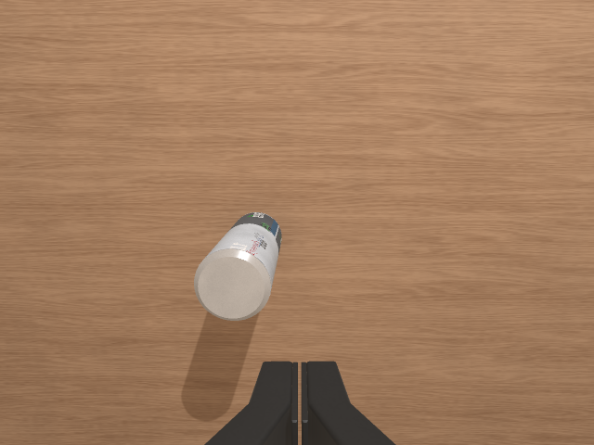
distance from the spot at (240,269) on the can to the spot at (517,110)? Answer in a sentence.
In the real scene, the spot at (240,269) on the can and the spot at (517,110) are separated by 307 millimetres, point to point.
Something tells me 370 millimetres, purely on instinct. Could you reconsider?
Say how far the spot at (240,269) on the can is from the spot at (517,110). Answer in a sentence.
In the real scene, the spot at (240,269) on the can and the spot at (517,110) are separated by 307 millimetres, point to point.
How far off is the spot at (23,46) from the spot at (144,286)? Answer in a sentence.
Going straight from the spot at (144,286) to the spot at (23,46) covers 262 millimetres.
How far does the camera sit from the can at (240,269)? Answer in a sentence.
The depth of the can at (240,269) is 214 millimetres.
